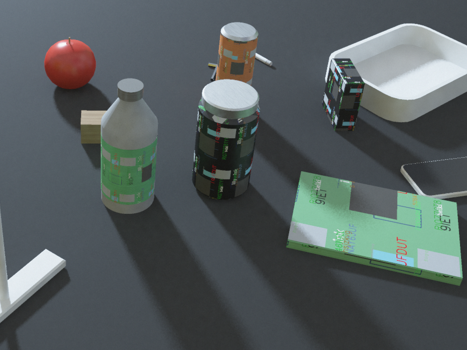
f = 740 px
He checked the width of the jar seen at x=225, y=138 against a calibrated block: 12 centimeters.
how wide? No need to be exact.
12 centimeters
